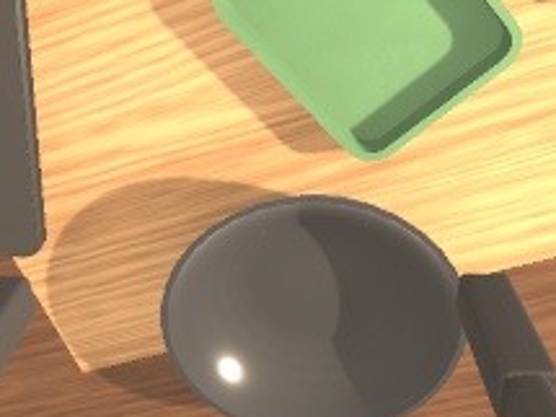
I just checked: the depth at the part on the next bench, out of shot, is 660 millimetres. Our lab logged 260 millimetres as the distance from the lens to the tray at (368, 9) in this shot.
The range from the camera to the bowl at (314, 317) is 355 millimetres.
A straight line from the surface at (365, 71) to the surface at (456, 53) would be 43 millimetres long.
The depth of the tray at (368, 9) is 260 millimetres.
